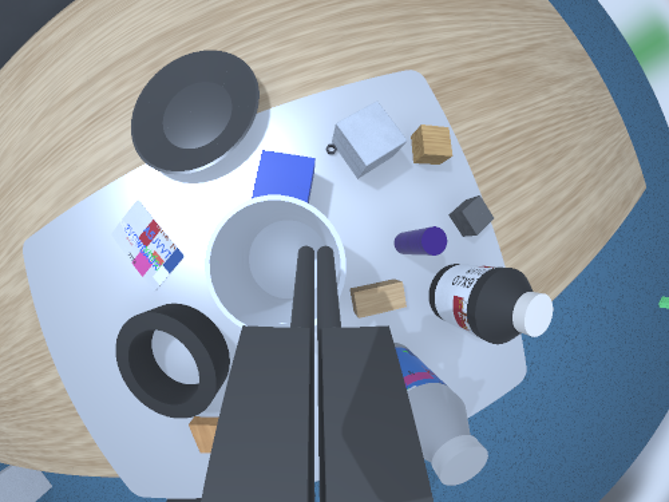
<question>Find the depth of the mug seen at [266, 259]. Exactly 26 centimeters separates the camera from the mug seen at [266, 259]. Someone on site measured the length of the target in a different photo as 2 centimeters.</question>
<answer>26 centimeters</answer>
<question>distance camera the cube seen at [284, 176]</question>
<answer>22 centimeters</answer>
